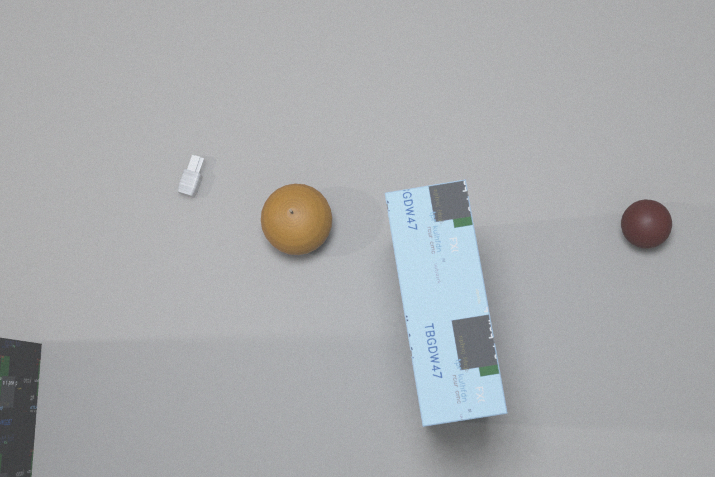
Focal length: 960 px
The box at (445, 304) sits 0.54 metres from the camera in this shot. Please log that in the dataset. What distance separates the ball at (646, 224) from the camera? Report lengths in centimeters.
About 66.7 cm.
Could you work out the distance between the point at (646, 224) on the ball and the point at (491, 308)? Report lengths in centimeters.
About 12.4 cm.
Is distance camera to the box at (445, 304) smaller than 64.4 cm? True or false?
True.
